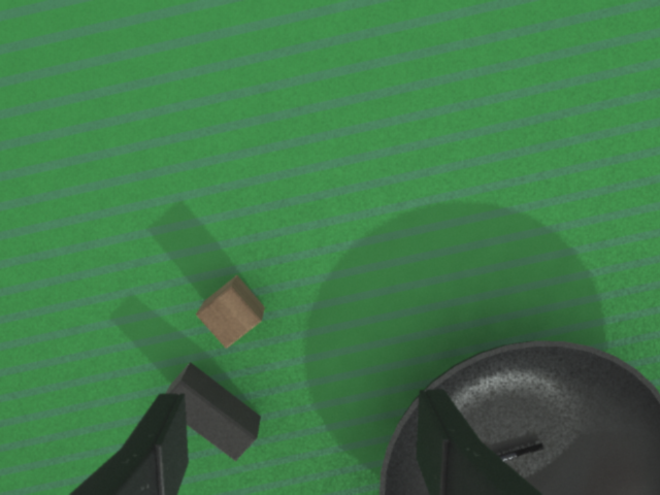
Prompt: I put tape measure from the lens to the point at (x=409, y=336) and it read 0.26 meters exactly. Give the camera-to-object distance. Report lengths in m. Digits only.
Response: 0.26

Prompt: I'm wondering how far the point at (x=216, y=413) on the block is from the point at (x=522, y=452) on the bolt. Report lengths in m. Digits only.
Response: 0.16

